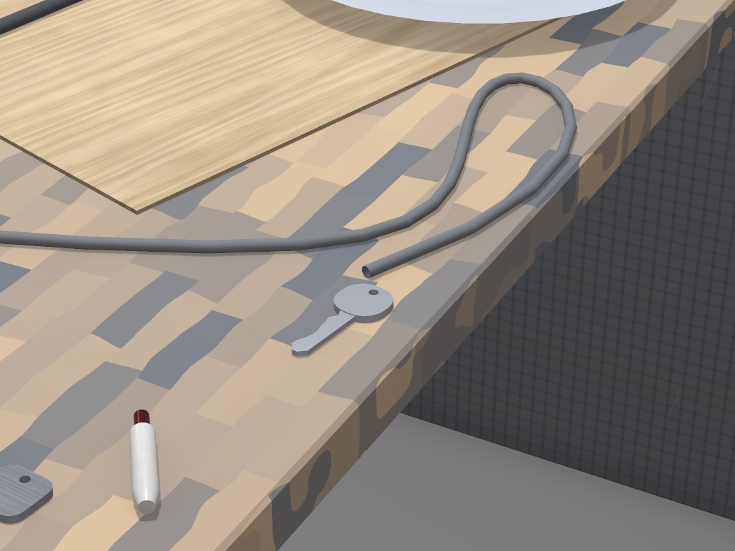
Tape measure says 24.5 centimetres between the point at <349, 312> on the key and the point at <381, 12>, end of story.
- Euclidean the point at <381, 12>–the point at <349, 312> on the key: 24.5 centimetres
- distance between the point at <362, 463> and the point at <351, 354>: 100.4 centimetres
